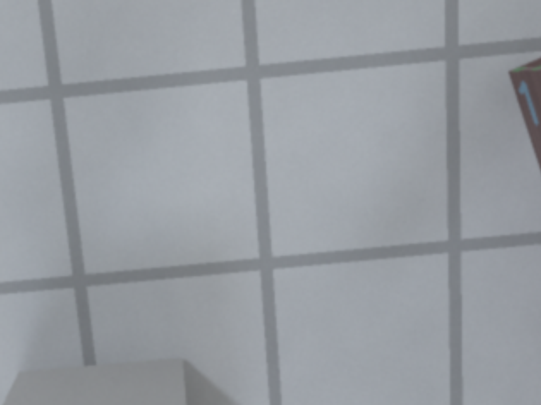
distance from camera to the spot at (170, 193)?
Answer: Looks like 15.5 cm.
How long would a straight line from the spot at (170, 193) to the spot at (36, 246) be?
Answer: That's roughly 3.4 cm.
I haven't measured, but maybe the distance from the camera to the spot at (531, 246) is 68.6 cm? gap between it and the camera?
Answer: 17.1 cm, roughly.
